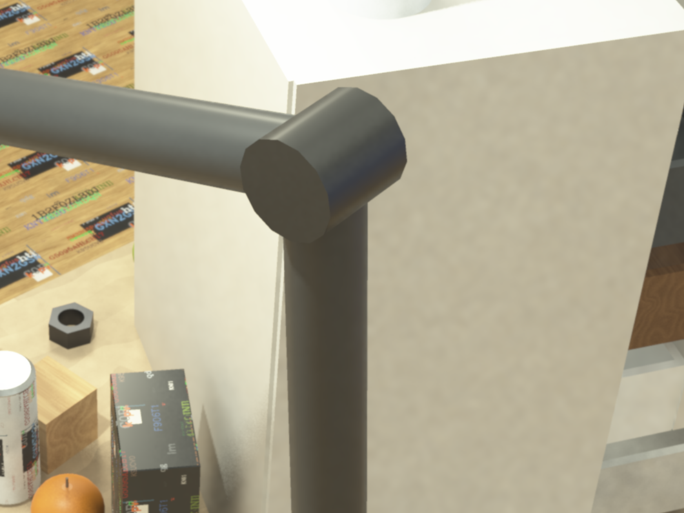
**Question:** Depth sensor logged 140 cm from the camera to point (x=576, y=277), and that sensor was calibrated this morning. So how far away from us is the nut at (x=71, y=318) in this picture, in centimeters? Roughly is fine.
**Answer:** 181 cm

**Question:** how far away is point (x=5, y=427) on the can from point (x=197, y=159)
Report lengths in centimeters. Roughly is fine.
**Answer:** 60 cm

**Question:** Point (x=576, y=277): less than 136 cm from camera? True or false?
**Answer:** False

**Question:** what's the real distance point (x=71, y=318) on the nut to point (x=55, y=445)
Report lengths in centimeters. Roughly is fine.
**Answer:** 19 cm

